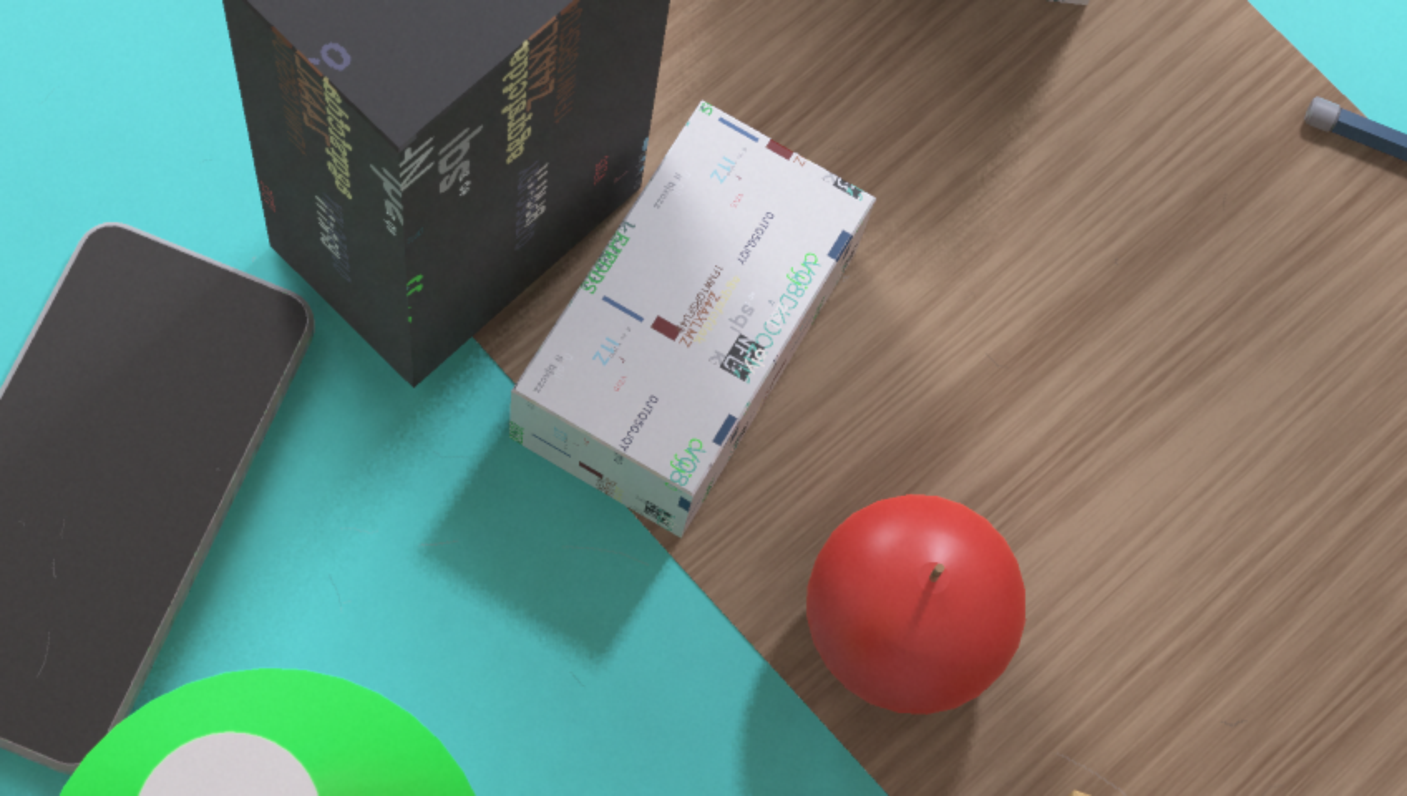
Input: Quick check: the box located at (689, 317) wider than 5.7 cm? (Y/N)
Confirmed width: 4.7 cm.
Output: N
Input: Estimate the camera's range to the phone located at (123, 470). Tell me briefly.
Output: The distance from the camera to the phone located at (123, 470) is 54.7 cm.
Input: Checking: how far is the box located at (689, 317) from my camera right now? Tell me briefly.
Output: The camera sees the box located at (689, 317) at a depth of 54.2 cm.
